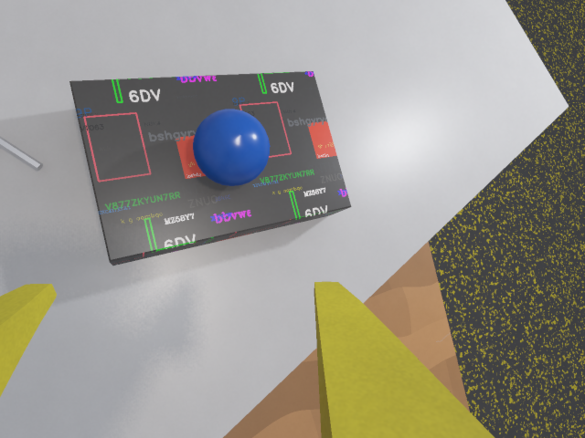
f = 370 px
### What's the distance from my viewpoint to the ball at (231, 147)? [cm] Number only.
17.6

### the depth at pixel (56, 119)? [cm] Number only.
21.3

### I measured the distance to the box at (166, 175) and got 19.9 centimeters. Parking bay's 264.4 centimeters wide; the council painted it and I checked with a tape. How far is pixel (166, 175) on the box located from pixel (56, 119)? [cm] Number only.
7.7

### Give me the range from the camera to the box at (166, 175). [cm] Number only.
19.9

